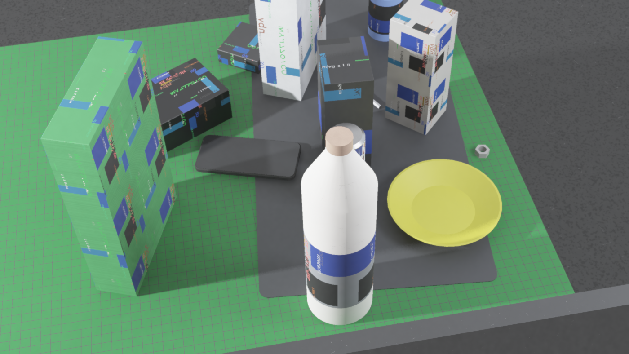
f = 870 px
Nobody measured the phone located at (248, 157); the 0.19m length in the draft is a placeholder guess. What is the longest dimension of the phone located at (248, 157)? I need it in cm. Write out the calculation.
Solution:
Distance ≈ 133.7 cm
Opposite edges: (198, 152), (298, 162)
Size in the image = √((298 − 198)² + (162 − 152)²) = 100 px
Actual size = distance × size in the image ÷ focal length = 133.7 × 100 ÷ 870 = 15.4 cm
